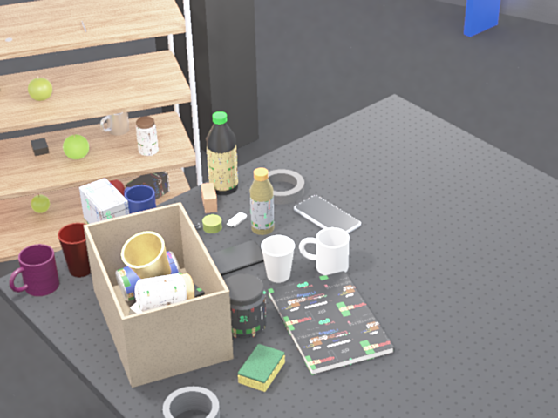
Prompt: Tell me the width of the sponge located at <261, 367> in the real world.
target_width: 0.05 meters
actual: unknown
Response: around 0.06 meters

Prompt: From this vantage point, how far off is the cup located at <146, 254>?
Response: around 2.02 meters

